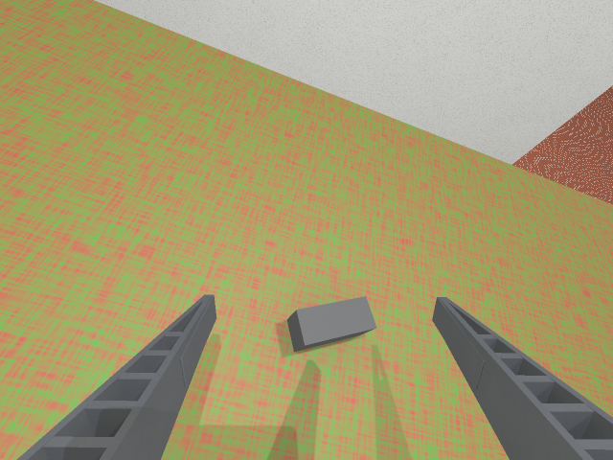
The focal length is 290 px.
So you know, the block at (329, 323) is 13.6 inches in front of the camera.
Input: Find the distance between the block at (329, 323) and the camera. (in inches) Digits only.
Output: 13.6
